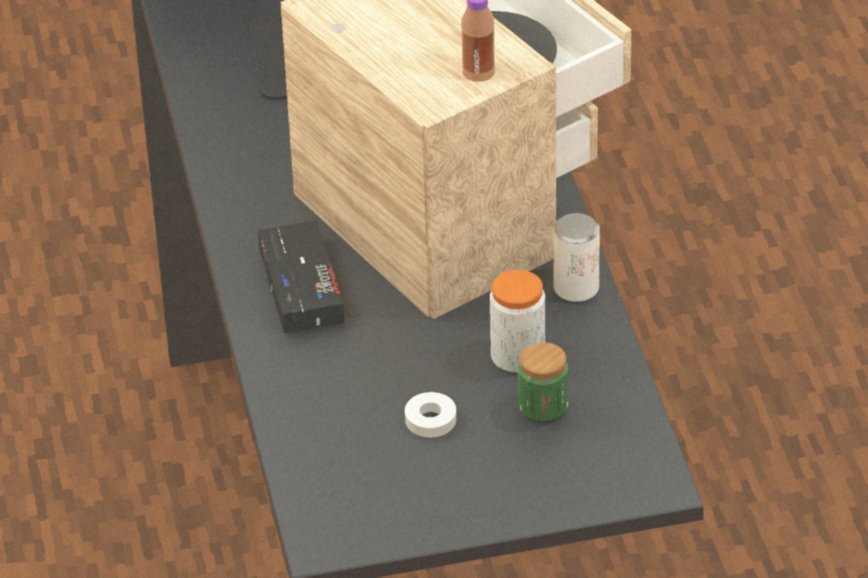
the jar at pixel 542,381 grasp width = 0.07 metres
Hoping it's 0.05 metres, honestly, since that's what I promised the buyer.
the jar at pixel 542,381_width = 0.07 metres
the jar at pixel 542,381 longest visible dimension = 0.11 metres
